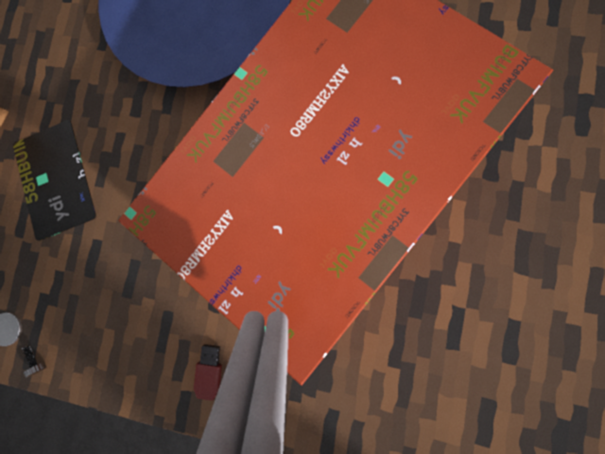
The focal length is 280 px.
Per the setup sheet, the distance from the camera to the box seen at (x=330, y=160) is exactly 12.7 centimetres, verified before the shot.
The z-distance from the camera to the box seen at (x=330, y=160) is 12.7 centimetres.
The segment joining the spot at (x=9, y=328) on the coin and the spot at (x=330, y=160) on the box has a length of 27.7 centimetres.
